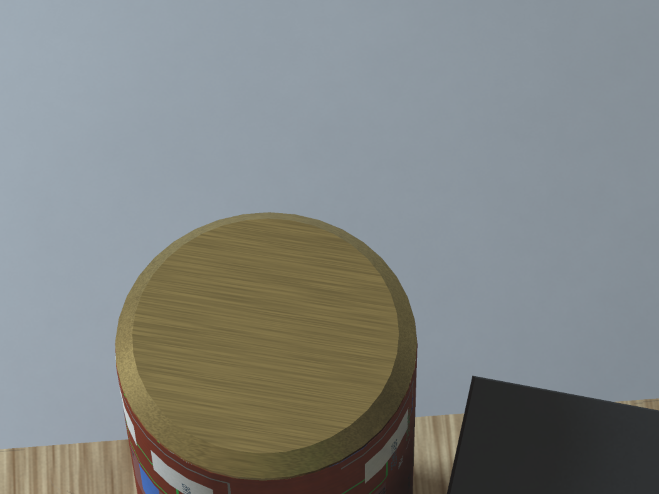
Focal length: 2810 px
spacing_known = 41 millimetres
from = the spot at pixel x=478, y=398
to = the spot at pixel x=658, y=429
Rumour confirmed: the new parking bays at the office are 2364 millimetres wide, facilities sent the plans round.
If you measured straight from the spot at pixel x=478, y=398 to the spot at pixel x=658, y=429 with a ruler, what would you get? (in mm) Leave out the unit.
41

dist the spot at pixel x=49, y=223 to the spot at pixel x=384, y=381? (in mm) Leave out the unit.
188

